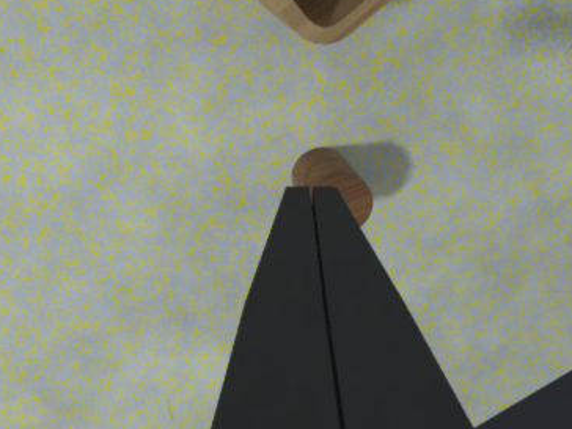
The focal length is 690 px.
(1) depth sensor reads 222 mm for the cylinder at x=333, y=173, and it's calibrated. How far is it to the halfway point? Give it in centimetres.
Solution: 11.1 centimeters
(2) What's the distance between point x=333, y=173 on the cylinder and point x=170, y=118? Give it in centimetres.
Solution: Approx. 5.7 centimeters
